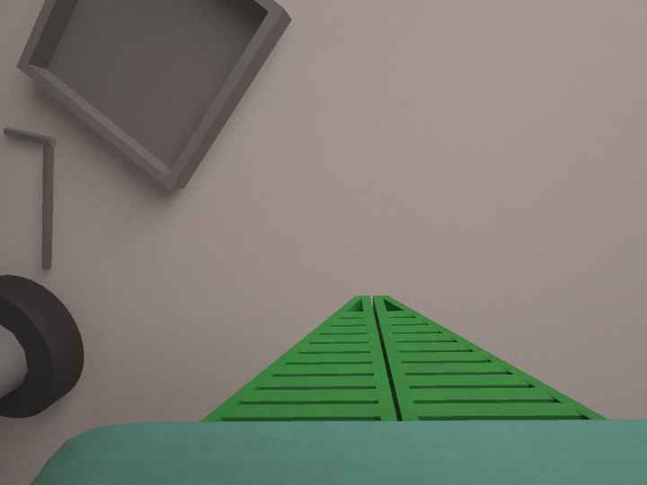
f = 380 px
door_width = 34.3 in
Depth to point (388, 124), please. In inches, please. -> Approximately 7.1 in
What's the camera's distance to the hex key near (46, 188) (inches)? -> Approximately 8.4 in
